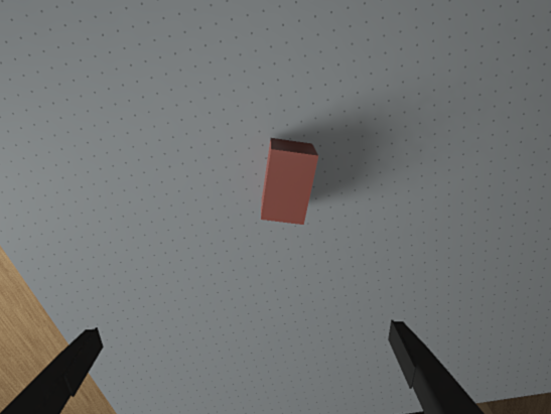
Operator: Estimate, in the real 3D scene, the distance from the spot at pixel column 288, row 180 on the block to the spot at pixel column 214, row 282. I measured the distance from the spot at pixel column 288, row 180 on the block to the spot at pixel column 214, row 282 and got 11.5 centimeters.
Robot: 11.5 centimeters
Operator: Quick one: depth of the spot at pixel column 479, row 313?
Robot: 27.3 centimeters
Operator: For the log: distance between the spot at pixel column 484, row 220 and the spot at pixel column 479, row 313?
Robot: 9.2 centimeters
